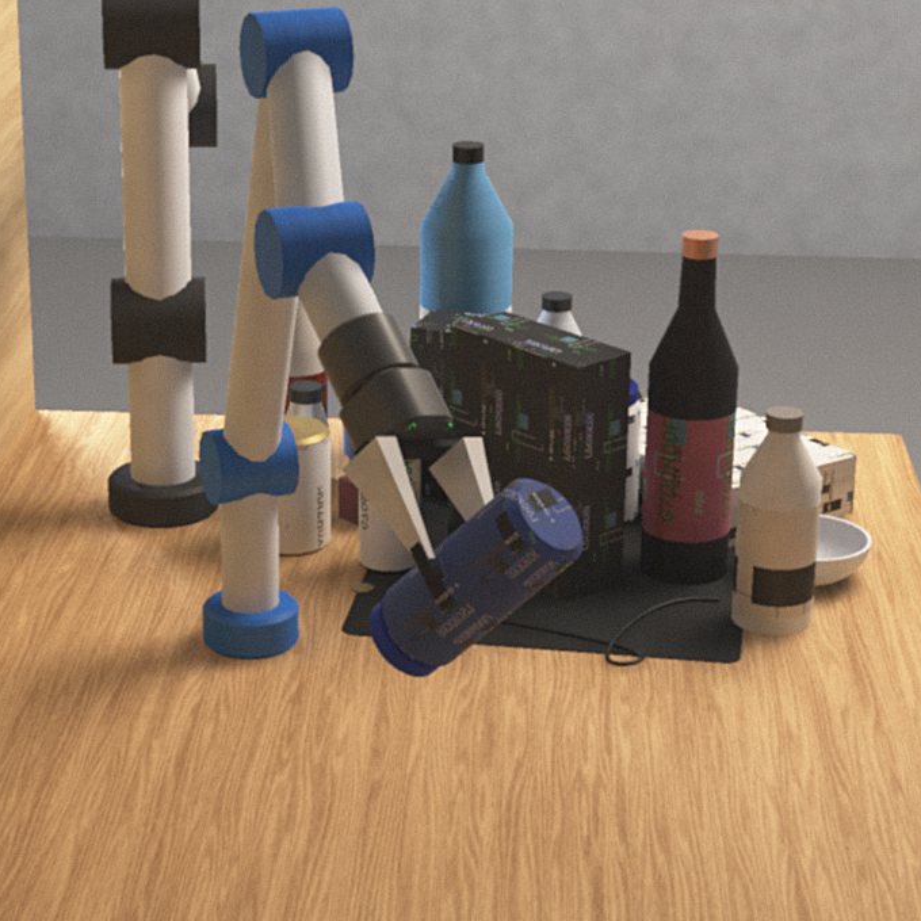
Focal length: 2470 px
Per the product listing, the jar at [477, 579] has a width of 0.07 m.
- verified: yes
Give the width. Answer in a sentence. Width-wise, the jar at [477, 579] comes in at 0.07 m.
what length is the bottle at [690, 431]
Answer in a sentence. The overall length of the bottle at [690, 431] works out to 0.36 m.
